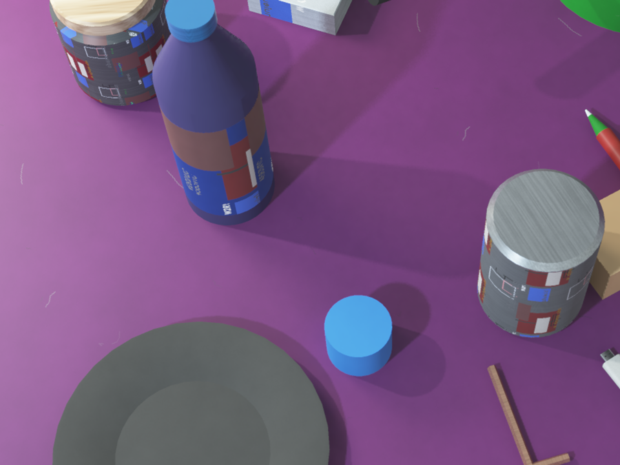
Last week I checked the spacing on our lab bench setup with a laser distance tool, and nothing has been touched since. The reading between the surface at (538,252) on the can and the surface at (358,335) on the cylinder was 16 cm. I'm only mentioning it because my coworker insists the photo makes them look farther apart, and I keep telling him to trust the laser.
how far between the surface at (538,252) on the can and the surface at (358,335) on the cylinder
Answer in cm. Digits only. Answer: 16
